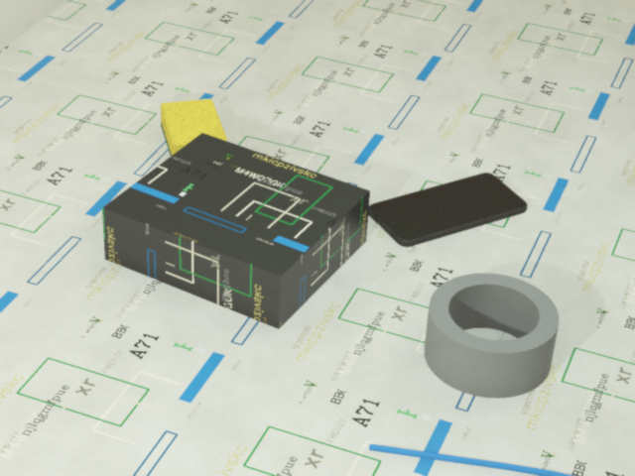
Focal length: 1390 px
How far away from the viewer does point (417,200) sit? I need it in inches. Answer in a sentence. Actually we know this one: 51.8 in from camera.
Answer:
It's 51.8 in away.
